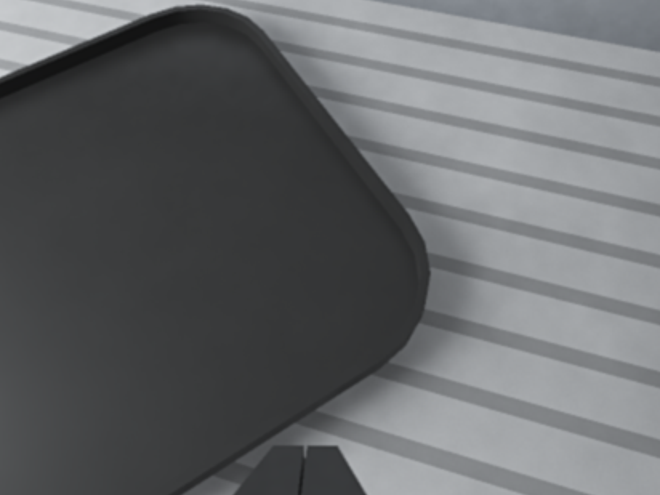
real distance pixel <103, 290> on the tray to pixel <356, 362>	0.14 meters
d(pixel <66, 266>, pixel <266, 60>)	0.18 meters
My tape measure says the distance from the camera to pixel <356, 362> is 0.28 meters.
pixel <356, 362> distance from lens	0.28 meters
